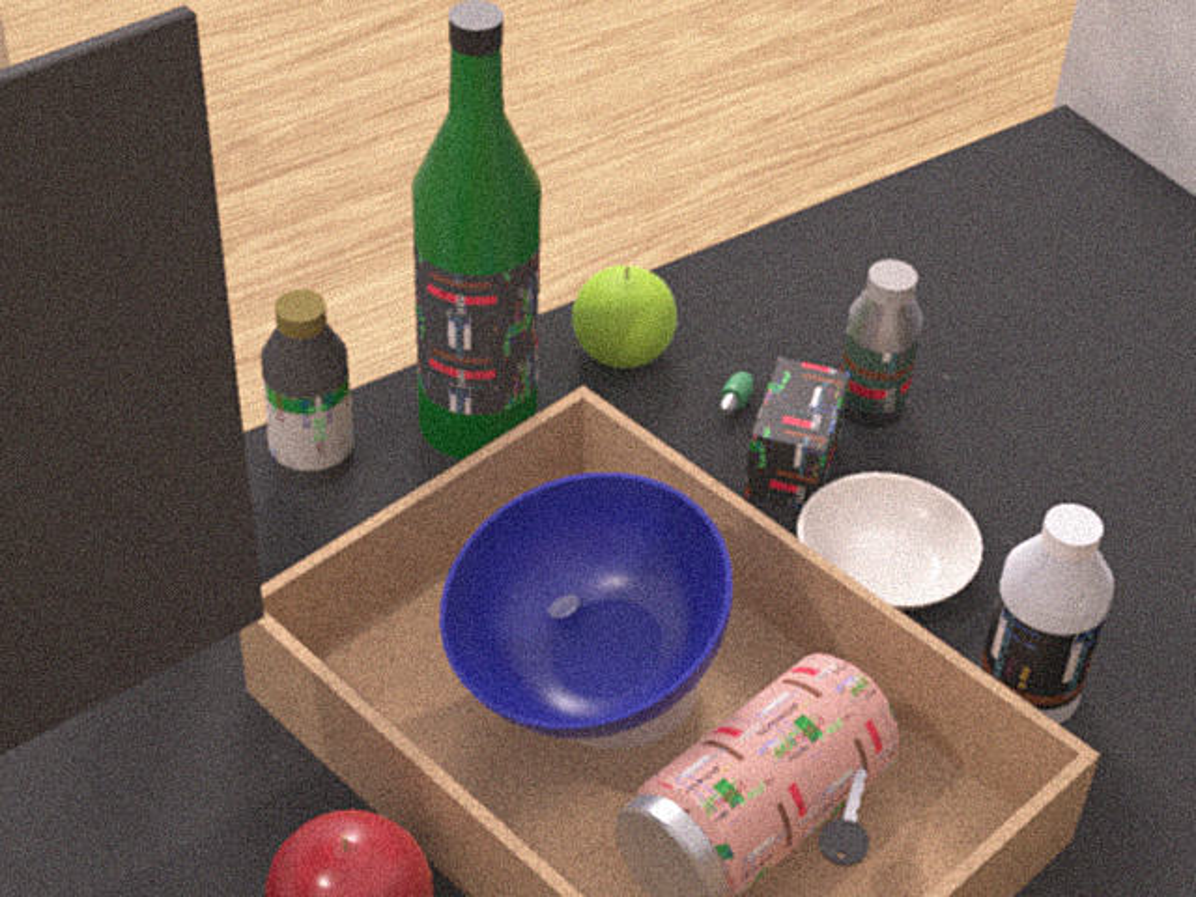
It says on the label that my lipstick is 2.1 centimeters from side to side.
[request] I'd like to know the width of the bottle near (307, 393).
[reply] 5.1 centimeters
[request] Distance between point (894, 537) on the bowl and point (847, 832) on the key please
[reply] 26.2 centimeters
